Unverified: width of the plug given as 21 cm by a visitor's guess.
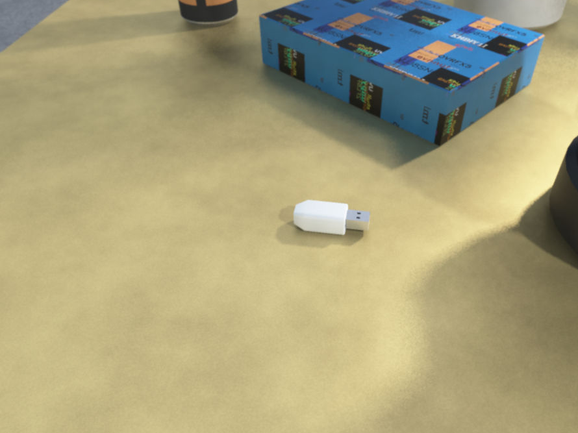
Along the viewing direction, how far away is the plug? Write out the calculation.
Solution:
True span ≈ 1.6 cm
Edges: (329, 233), (333, 203)
Span in pixels = √((333 − 329)² + (233 − 203)²) = 30 px
Focal length ≈ 510 px
Distance from the camera = focal length × true span / span in pixels = 510 × 1.6 / 30 = 27.2 cm
